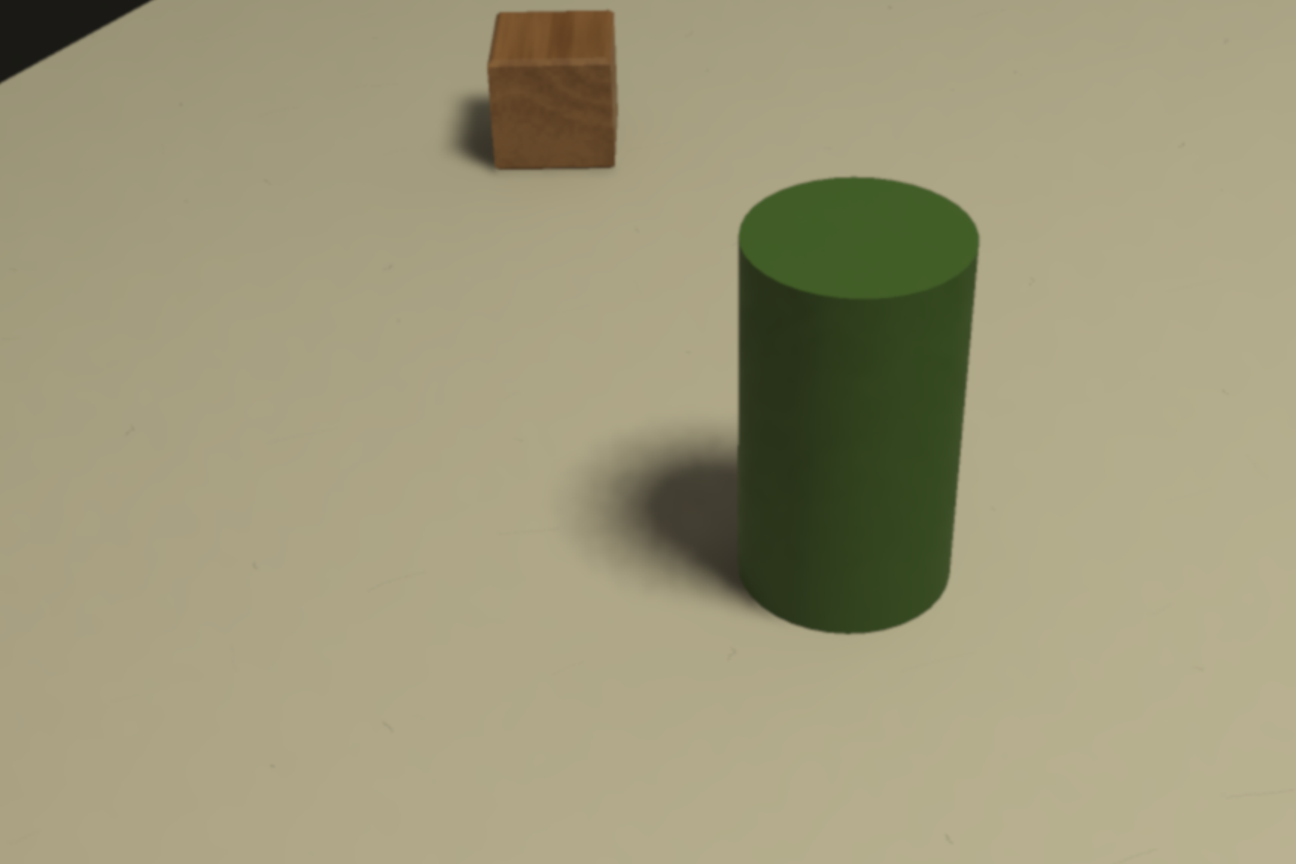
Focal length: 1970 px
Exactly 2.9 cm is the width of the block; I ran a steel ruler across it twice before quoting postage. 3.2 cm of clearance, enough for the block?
Yep
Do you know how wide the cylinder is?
3.6 cm wide.
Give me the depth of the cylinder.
The depth is 30.3 cm.
